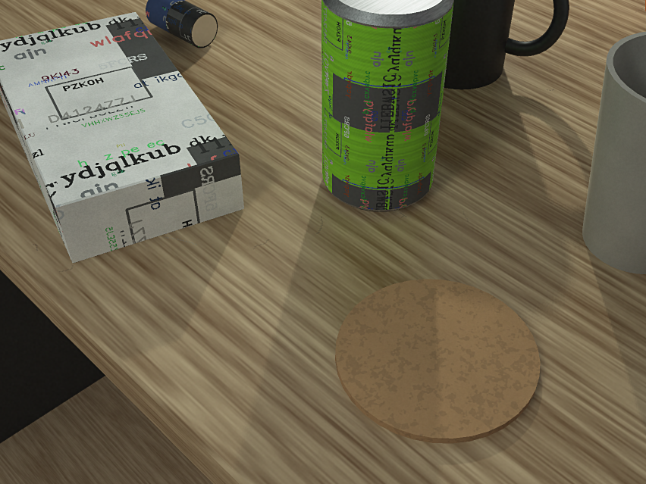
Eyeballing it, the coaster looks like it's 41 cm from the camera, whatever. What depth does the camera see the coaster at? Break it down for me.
True span ≈ 9.7 cm
Edge pixels: (335, 356), (539, 366)
Span in the image = √((539 − 335)² + (366 − 356)²) = 204 px
Focal length ≈ 820 px
Distance from the camera = focal length × true span ÷ span in the image = 820 × 9.7 ÷ 204 = 39.0 cm
